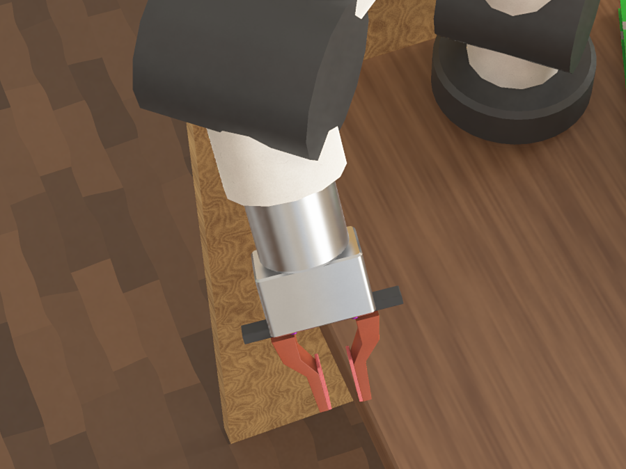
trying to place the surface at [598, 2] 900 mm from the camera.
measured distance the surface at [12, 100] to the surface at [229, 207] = 661 mm
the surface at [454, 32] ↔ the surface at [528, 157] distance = 108 mm
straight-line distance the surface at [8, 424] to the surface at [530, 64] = 815 mm
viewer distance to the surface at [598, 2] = 1150 mm
